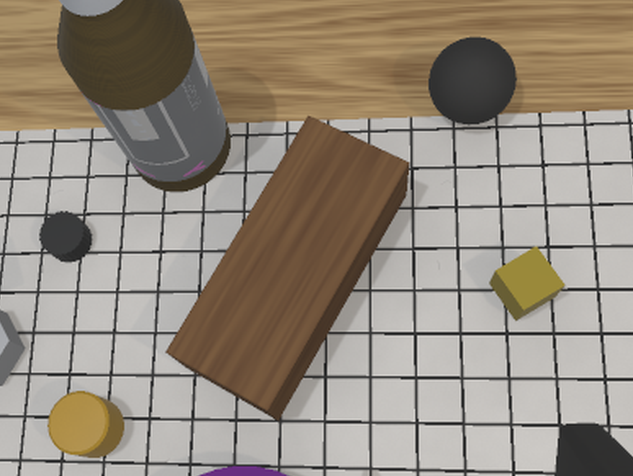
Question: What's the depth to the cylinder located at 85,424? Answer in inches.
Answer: Around 14.6 inches

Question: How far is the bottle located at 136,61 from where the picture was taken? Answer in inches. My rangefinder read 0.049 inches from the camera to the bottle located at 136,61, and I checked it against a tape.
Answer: About 12.8 inches, going by the photo. Is 0.049 inches a typo?

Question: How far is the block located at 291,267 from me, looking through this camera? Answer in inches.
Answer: Around 14.7 inches

